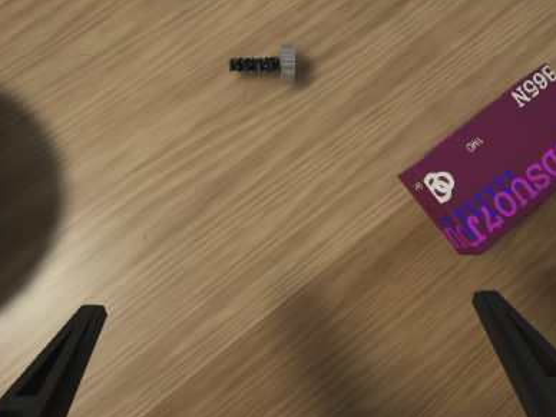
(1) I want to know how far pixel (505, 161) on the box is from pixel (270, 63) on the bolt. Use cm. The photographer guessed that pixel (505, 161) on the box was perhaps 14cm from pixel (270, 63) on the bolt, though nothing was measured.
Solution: Approximately 12.2 centimetres.
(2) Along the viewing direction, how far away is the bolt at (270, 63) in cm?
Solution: 20.9 centimetres from the camera.
